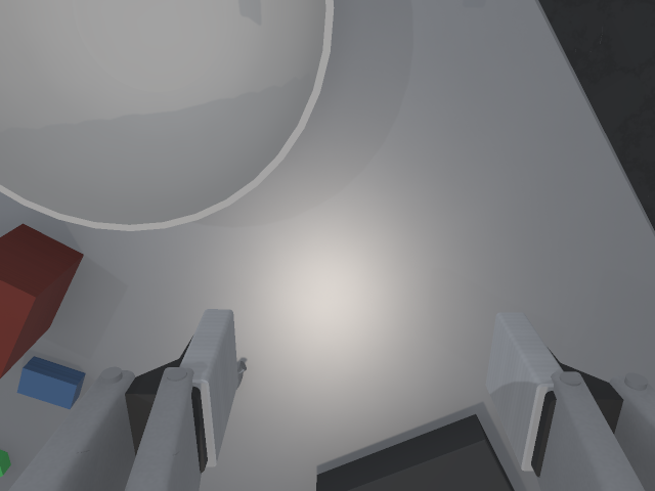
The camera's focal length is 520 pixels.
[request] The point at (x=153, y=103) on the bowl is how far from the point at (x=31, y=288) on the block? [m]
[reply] Approximately 0.112 m.
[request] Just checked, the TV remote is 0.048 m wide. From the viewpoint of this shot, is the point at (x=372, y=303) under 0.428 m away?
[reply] Yes.
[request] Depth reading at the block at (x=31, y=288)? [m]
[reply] Approximately 0.262 m.
